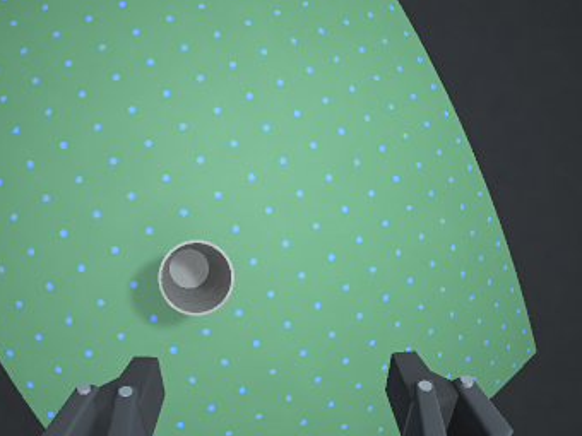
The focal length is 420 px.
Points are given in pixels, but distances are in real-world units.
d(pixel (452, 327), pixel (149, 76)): 0.59 m.
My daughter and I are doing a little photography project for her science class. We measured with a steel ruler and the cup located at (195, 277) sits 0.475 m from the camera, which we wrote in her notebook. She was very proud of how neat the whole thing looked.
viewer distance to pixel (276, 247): 0.511 m.
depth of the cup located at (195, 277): 0.475 m.
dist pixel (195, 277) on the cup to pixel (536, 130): 1.712 m.
